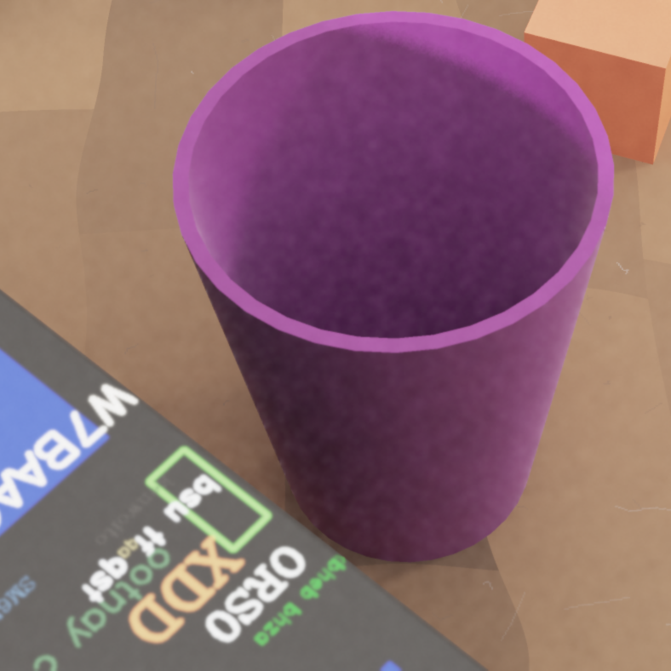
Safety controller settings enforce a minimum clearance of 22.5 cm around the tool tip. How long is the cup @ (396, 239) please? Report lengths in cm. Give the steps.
Depth ≈ 38.0 cm
Opposite edges: (324, 21), (524, 487)
Size in pixels = √((524 - 324)² + (487 - 21)²) = 507 px
Focal length ≈ 1760 px
Real size = depth × size in pixels / focal length = 38.0 × 507 / 1760 = 10.9 cm
